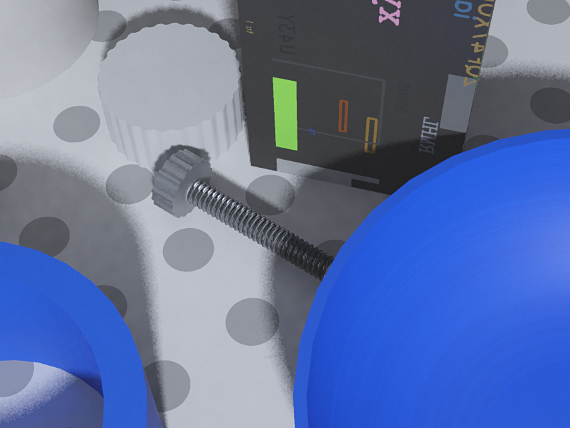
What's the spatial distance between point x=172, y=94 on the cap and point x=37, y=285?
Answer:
89 millimetres
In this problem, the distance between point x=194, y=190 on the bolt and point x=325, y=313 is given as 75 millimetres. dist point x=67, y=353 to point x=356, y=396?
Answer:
76 millimetres
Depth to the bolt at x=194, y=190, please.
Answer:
294 millimetres
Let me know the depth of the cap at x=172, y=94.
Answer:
304 millimetres
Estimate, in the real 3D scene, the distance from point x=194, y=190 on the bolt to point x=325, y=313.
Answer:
75 millimetres
